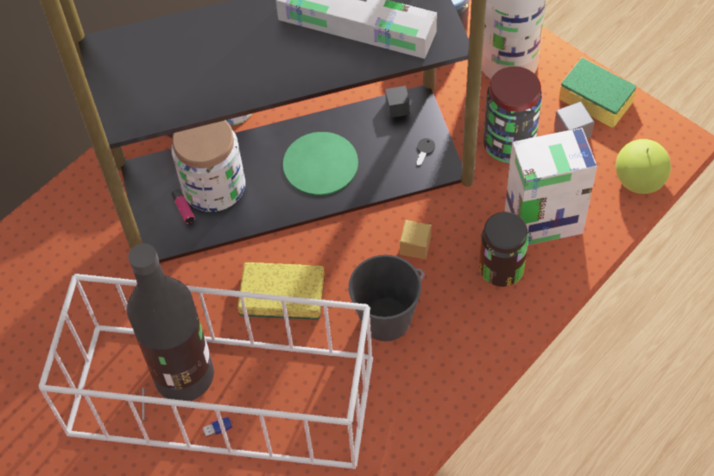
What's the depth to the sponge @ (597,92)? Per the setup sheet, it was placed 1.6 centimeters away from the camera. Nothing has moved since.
I think there's been a mix-up: it looks like 183 centimeters, not 1.6 centimeters.
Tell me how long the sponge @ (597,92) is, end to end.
~10 centimeters
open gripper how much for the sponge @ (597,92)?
~7 centimeters
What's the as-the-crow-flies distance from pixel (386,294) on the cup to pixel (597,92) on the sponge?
~43 centimeters
